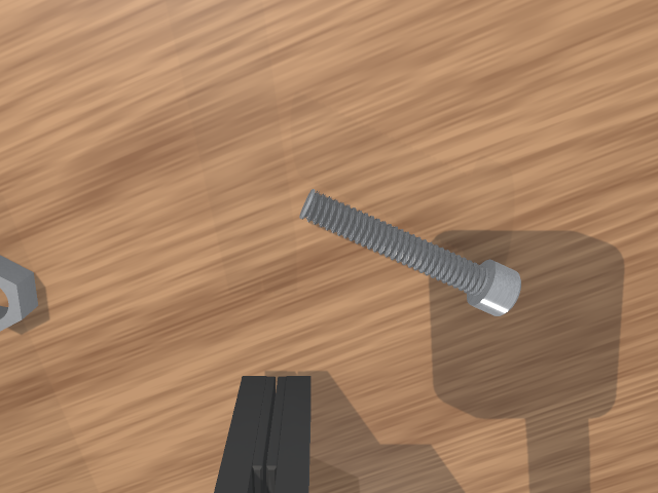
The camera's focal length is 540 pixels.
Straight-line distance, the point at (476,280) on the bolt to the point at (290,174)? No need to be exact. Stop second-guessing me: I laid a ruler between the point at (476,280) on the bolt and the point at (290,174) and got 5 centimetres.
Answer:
The 3D distance between the point at (476,280) on the bolt and the point at (290,174) comes to 5 centimetres.
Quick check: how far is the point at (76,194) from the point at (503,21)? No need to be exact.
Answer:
From the point at (76,194) to the point at (503,21) it is 10 centimetres.
